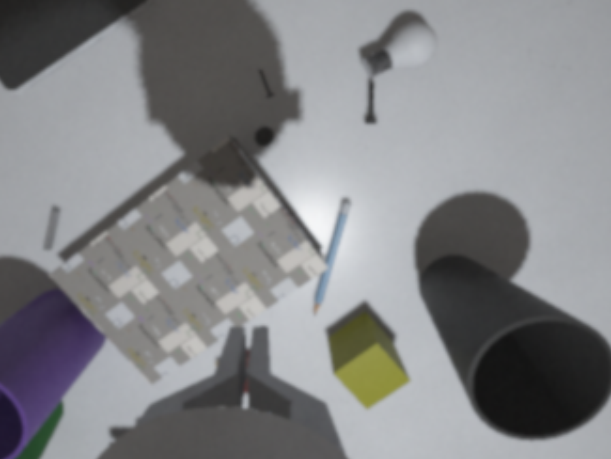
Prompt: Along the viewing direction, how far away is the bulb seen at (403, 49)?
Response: 24 cm.

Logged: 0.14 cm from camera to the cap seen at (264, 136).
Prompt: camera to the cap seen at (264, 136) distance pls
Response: It looks closer to 27 cm, so I'd double-check that 0.14 cm.

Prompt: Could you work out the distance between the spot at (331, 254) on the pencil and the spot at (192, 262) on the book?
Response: 12 cm.

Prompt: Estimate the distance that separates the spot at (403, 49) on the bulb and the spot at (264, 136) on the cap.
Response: 12 cm.

